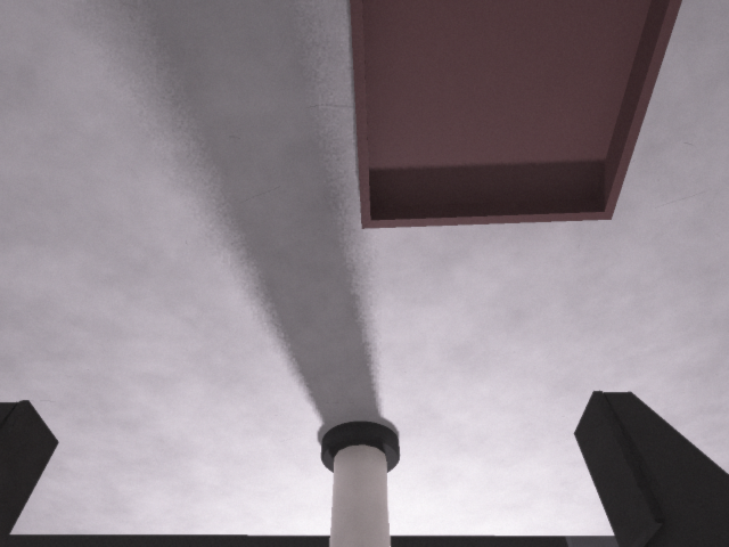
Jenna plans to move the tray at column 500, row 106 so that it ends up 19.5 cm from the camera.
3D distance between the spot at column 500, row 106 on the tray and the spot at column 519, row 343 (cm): 23.3
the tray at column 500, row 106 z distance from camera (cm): 31.4
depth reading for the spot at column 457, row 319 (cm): 43.5
